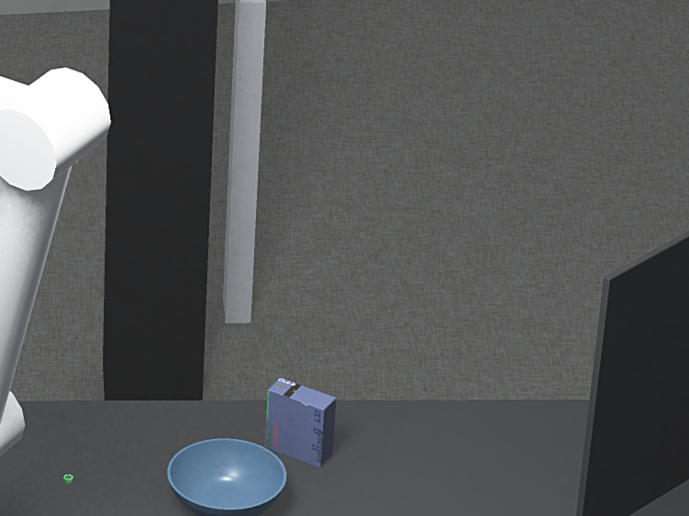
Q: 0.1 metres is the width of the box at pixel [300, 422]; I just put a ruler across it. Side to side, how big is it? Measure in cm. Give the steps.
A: Real size = 10.0 cm (as stated)
Answer: 10.0 cm
